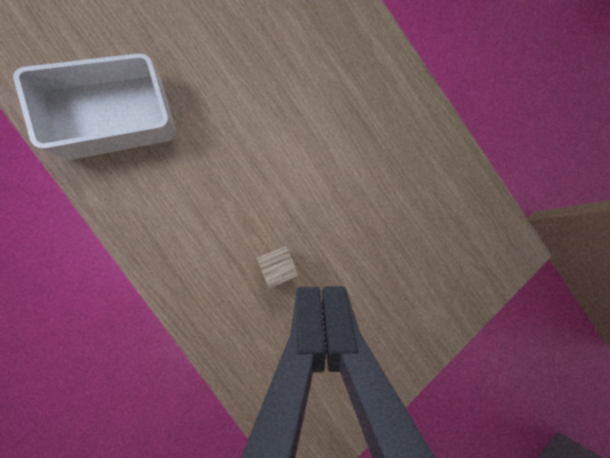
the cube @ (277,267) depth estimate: 0.31 m.
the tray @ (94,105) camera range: 0.32 m.
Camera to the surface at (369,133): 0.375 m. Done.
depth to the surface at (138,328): 0.866 m.
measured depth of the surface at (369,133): 0.375 m.
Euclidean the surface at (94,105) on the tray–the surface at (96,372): 0.921 m.
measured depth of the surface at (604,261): 1.059 m.
